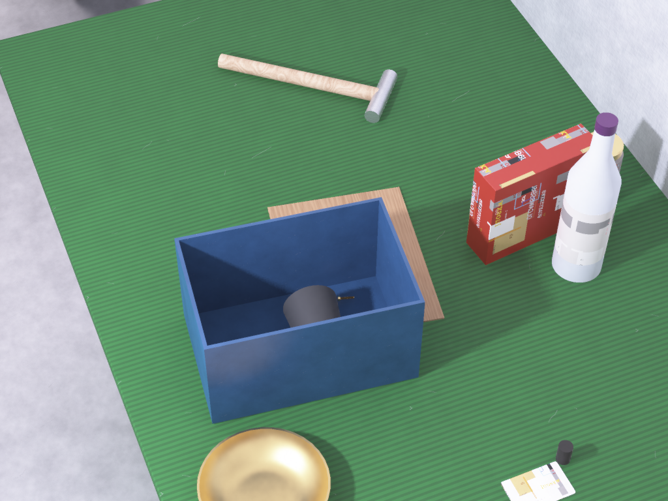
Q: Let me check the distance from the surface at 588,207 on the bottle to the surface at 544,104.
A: 0.43 meters
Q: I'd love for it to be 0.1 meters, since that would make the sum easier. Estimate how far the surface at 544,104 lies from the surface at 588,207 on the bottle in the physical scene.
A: 0.43 meters
